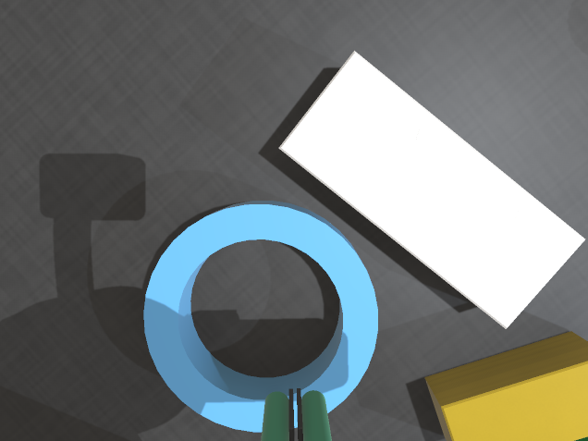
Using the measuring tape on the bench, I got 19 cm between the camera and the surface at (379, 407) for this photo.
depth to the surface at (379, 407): 19 cm
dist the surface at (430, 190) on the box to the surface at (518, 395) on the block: 8 cm
